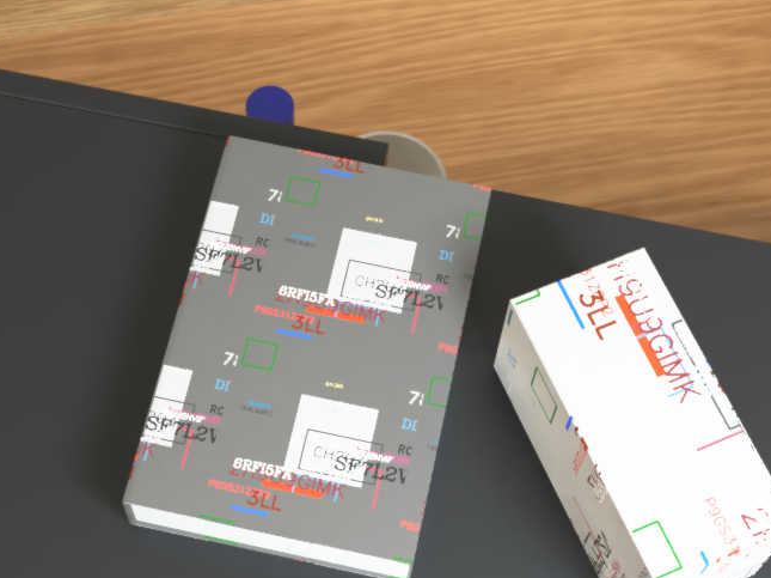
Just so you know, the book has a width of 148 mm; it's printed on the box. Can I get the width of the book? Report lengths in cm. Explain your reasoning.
Actual span ≈ 14.8 cm, as given
Answer: 14.8 cm
